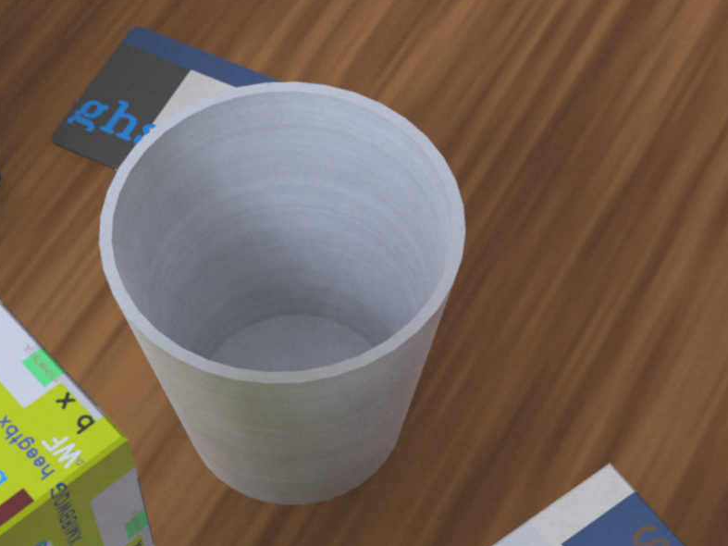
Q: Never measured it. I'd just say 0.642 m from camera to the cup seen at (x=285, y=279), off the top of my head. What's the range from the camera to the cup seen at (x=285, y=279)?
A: 0.503 m
